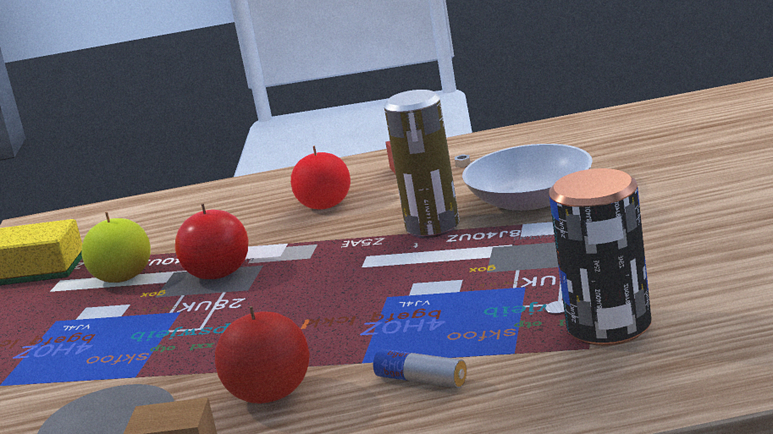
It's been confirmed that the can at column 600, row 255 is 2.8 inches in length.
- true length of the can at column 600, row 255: 2.8 inches.
